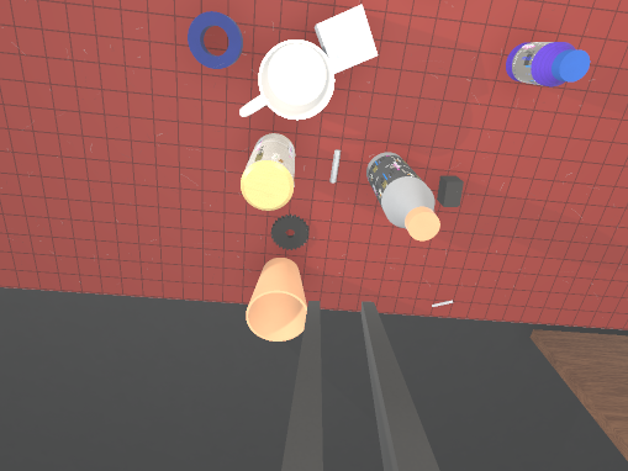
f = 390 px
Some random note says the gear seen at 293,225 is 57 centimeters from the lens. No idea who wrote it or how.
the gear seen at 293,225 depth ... 53.9 centimeters
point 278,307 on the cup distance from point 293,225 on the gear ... 12 centimeters
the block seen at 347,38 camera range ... 37.7 centimeters
